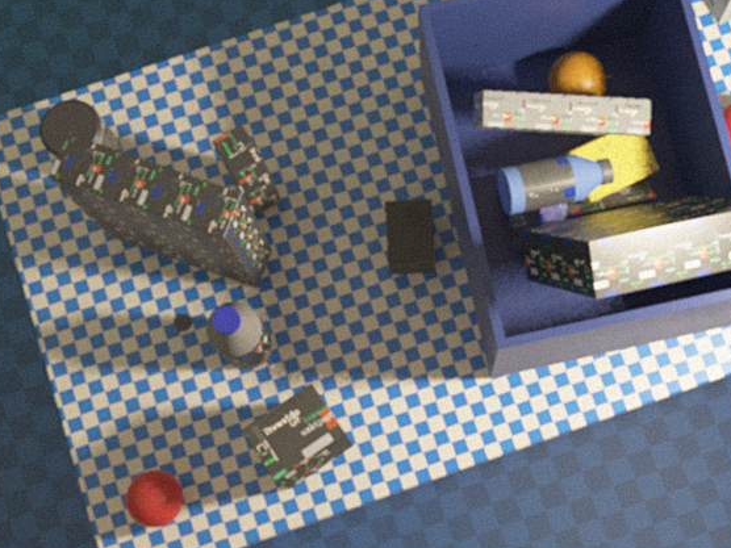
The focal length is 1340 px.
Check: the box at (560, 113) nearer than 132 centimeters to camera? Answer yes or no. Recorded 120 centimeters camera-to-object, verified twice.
Yes
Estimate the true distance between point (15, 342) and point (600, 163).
119 centimeters
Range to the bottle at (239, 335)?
120 centimeters
